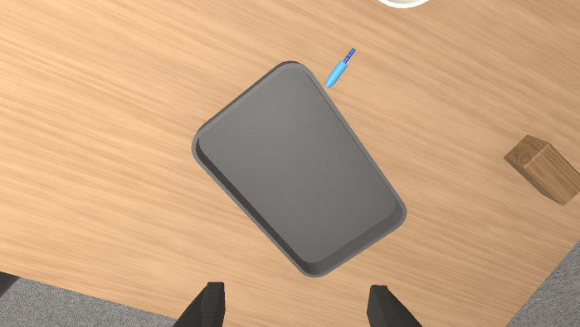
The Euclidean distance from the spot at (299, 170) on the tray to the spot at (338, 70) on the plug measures 3.9 inches.
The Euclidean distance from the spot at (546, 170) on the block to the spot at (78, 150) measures 17 inches.
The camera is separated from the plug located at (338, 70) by 12 inches.
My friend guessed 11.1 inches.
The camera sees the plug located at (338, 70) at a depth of 12 inches.
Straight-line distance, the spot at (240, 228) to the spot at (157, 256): 3.6 inches.
